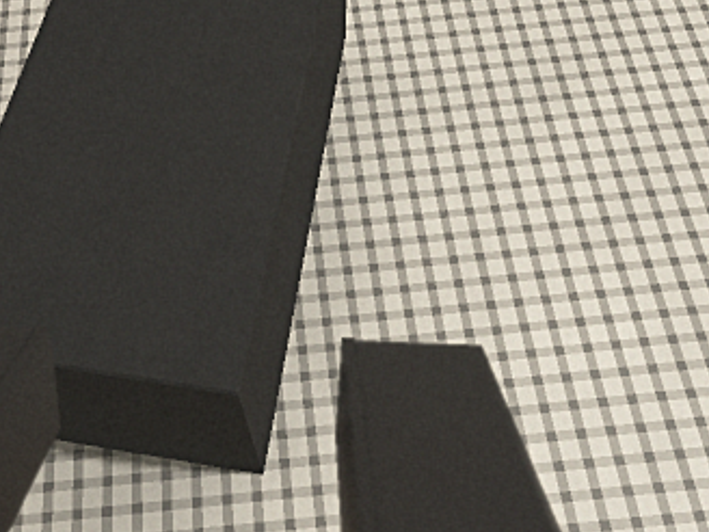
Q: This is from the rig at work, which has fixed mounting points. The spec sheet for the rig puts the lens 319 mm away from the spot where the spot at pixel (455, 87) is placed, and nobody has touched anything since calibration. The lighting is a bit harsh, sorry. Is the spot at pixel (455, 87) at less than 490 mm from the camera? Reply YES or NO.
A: YES
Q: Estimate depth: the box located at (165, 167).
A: 204 mm
